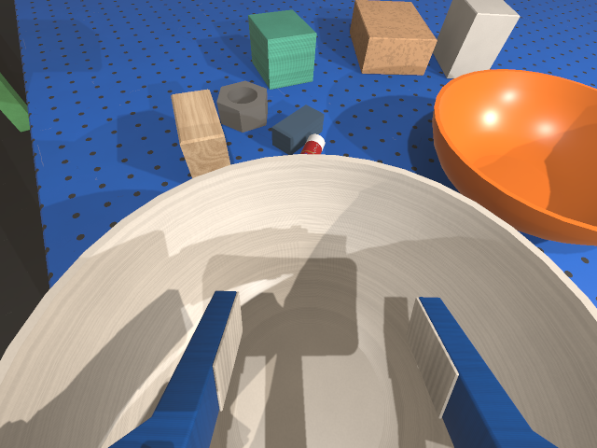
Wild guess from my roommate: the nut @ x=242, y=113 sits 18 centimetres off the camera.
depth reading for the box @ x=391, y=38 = 27.4 centimetres
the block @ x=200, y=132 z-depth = 17.5 centimetres
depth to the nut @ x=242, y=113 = 22.5 centimetres
